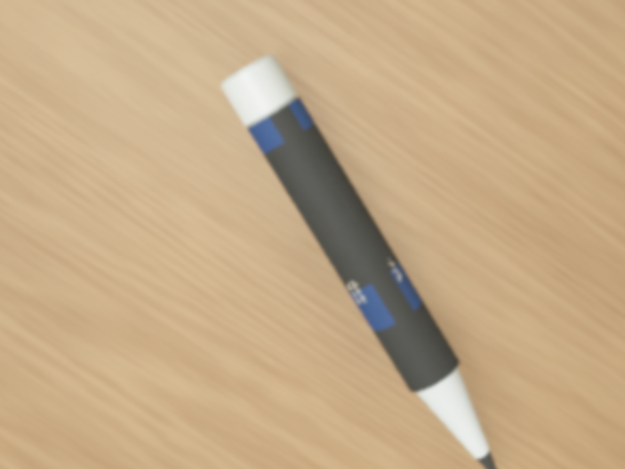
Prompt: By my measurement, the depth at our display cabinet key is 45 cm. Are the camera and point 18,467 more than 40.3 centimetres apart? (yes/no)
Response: no

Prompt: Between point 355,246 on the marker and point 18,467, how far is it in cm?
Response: 13.3

